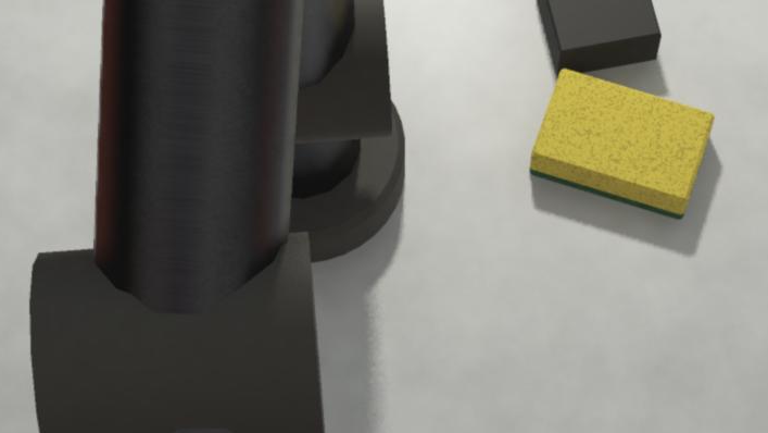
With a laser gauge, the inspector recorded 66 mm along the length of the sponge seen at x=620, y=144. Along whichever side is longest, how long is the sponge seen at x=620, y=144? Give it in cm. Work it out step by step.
True size: about 6.6 cm (from the question)
There's nothing to calculate: the length is 6.6 cm.
